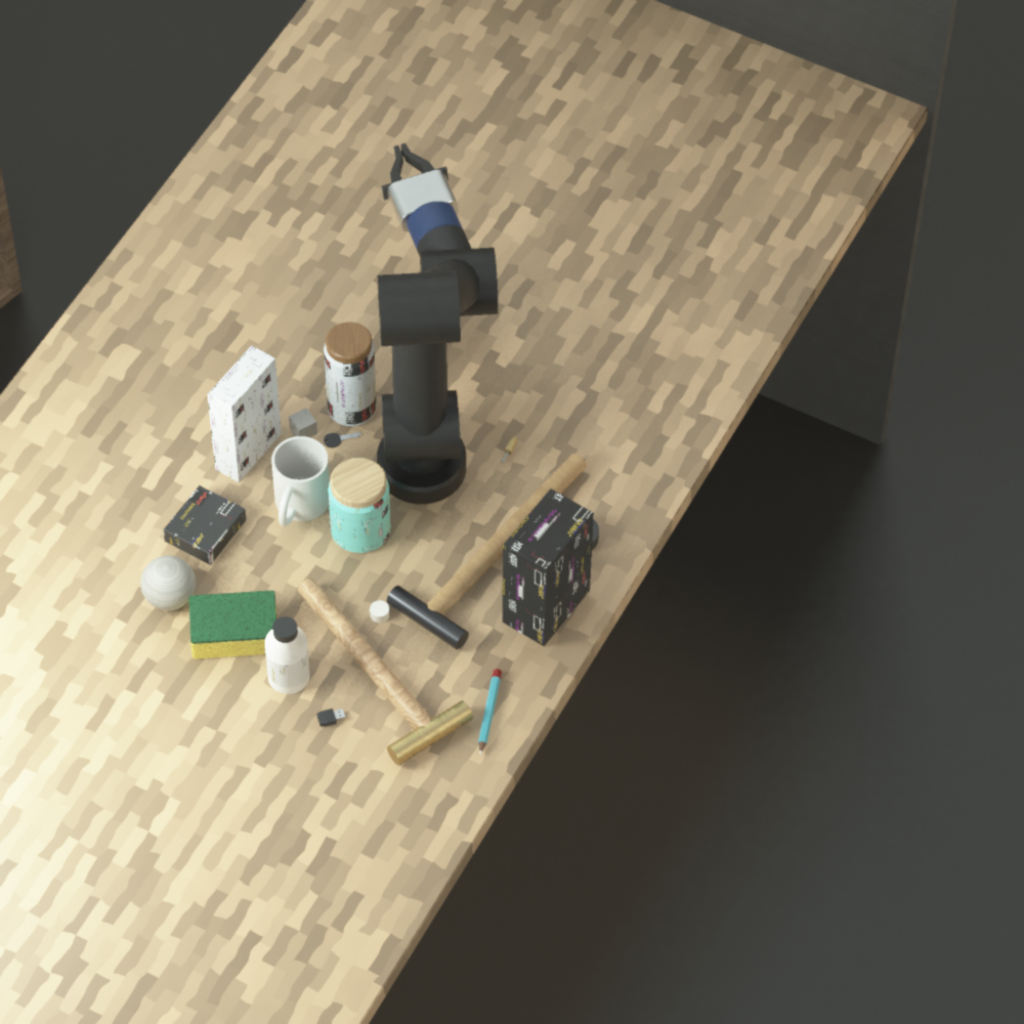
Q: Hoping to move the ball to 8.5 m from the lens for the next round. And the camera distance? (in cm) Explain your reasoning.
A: True size ≈ 6.5 cm
Edge pixels: (143, 570), (191, 594)
Apparent size = √((191 - 143)² + (594 - 570)²) = 54 px
Focal length ≈ 3460 px
Distance = focal length · true size / apparent size = 3460 · 6.5 / 54 = 416.5 cm
